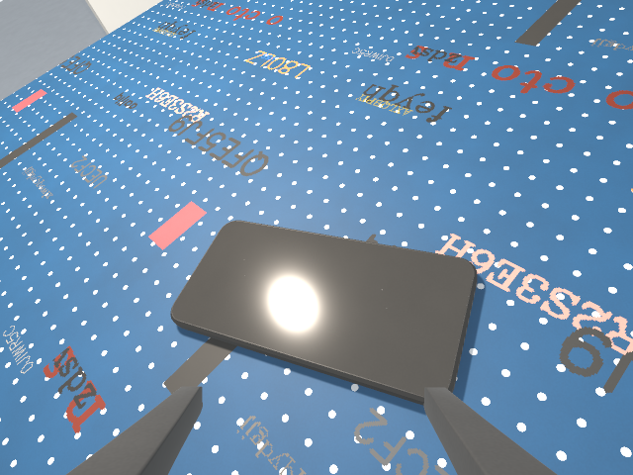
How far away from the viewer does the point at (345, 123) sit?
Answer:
32.2 cm
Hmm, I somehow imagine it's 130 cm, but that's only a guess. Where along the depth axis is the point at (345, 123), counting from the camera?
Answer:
32.2 cm
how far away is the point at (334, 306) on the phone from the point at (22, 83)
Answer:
275.3 cm
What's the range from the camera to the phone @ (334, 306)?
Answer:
21.8 cm
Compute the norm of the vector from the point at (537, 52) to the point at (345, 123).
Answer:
15 cm
